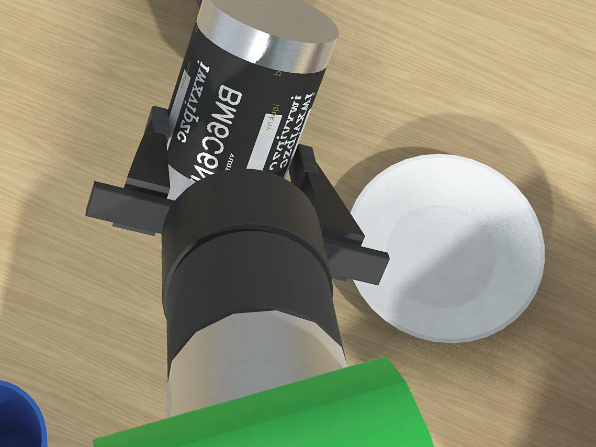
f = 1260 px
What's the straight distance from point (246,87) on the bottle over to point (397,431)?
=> Roughly 244 mm.
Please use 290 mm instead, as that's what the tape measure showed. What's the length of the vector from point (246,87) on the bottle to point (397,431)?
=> Straight line: 290 mm.
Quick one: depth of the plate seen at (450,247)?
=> That's 1071 mm.
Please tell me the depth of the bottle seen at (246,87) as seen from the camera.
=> The depth is 663 mm.
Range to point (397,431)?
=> 416 mm from the camera.
